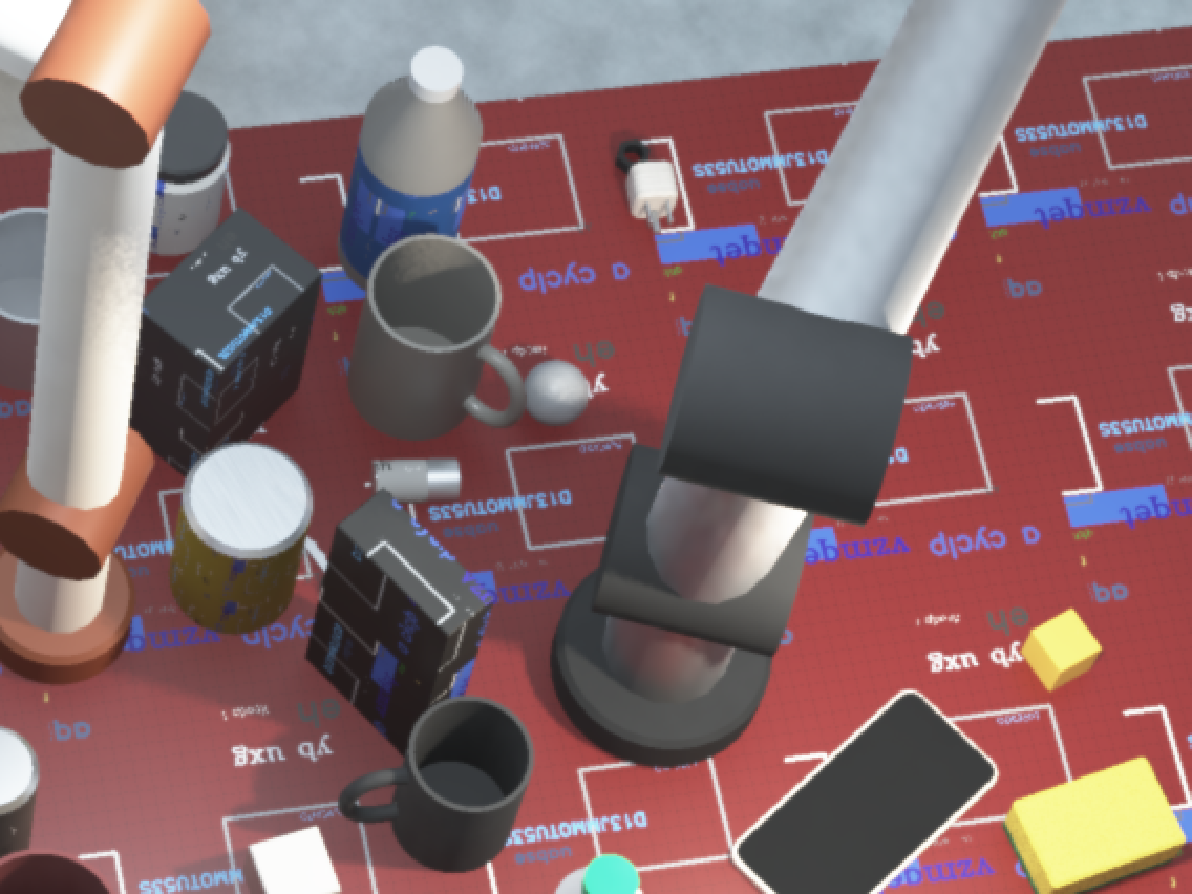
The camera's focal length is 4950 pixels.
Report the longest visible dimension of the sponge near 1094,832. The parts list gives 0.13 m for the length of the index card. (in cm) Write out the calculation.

Depth ≈ 287.8 cm
Endpoints: (1018, 858), (1167, 805)
Apparent span = √((1167 - 1018)² + (858 - 805)²) = 158 px
Physical span = depth · apparent span / focal length = 287.8 · 158 / 4950 = 9.2 cm
